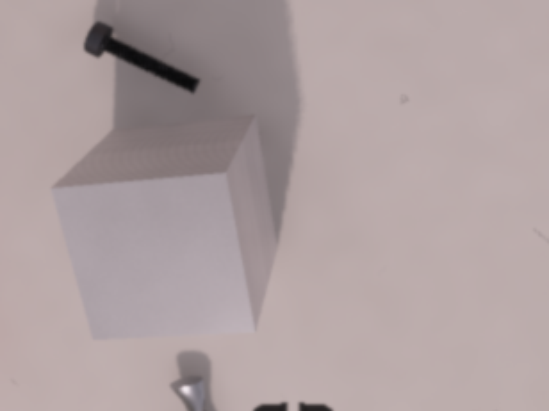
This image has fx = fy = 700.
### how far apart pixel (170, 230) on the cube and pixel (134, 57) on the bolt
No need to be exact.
5 centimetres

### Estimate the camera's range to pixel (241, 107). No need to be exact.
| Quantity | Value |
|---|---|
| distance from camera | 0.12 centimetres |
I think there's been a mix-up: it looks like 20 centimetres, not 0.12 centimetres.

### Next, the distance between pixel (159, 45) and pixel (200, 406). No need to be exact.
12 centimetres

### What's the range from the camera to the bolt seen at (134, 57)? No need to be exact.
19 centimetres

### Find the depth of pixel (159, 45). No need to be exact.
20 centimetres

